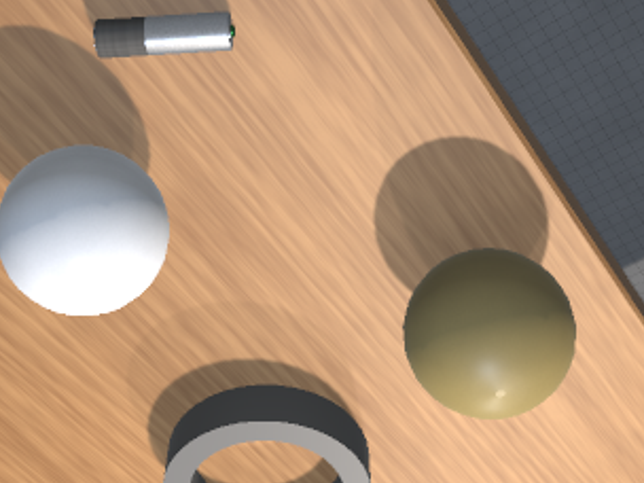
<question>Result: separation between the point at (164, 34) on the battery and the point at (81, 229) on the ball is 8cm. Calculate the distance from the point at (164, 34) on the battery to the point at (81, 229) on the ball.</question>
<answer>8cm</answer>
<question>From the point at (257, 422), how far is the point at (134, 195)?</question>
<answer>15cm</answer>
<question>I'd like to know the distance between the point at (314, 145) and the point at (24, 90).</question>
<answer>12cm</answer>
